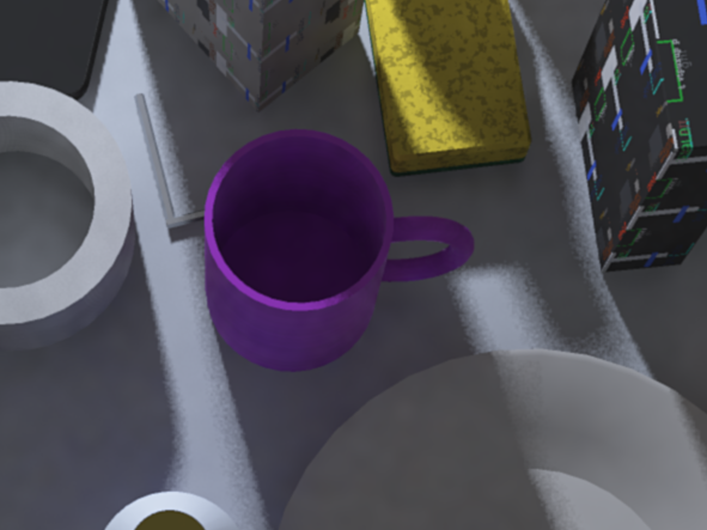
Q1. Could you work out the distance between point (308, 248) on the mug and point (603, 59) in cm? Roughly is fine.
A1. Approx. 15cm.

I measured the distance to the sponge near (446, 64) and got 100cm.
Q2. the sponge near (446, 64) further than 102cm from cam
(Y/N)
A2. N.

